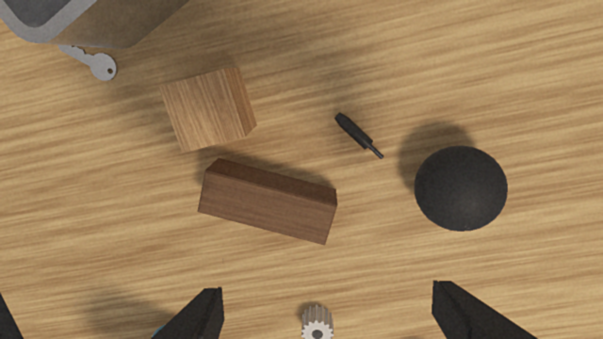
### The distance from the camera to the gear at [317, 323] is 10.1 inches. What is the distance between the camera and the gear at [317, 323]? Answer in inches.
10.1 inches

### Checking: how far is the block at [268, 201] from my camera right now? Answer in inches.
8.6 inches

